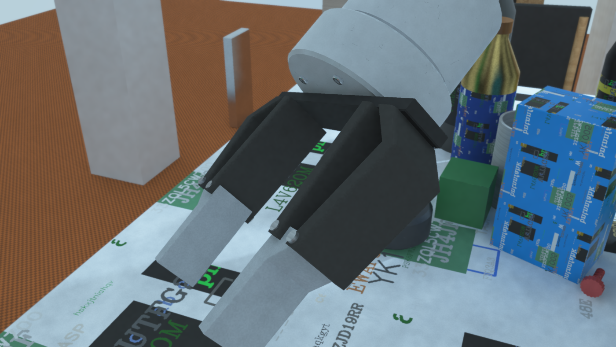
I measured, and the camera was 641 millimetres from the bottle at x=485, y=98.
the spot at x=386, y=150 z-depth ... 182 millimetres
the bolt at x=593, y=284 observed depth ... 505 millimetres
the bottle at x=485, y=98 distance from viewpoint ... 641 millimetres
